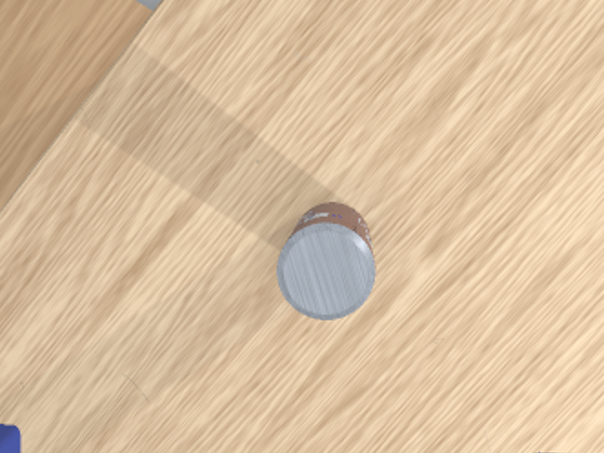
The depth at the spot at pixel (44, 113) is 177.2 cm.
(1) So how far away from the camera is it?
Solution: 177.2 cm
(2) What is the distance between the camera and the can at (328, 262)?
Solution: 55.9 cm
